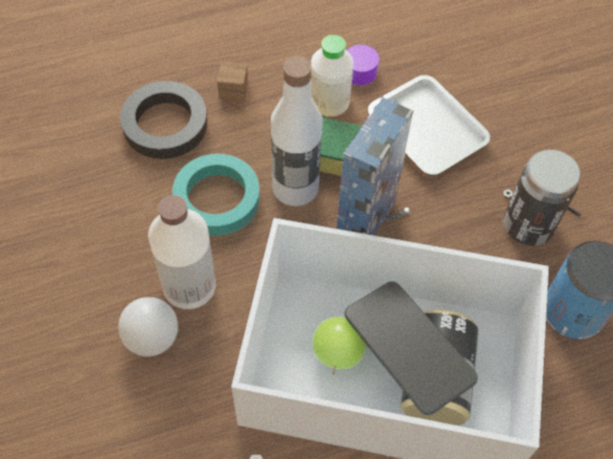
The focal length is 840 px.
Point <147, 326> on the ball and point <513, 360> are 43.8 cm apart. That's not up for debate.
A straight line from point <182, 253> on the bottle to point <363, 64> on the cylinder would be 44.9 cm long.
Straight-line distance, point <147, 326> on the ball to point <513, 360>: 43.8 cm.
